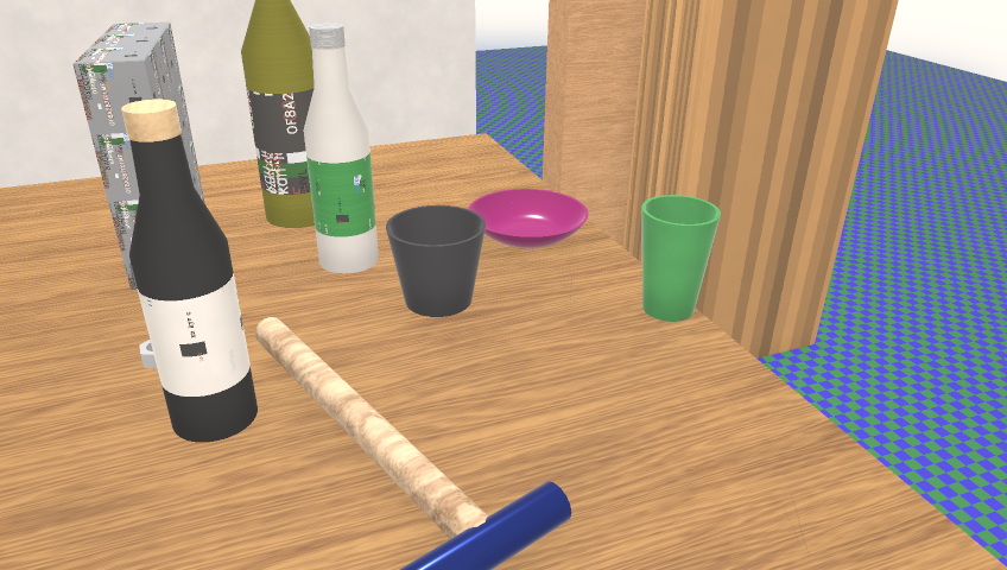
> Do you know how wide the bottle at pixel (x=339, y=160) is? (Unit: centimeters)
5.7 cm or so.
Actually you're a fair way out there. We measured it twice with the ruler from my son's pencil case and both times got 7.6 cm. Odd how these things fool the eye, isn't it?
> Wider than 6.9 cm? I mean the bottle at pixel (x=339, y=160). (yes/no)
Yes
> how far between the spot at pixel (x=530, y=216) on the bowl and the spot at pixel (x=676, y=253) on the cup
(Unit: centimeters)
I get 34.3 cm.
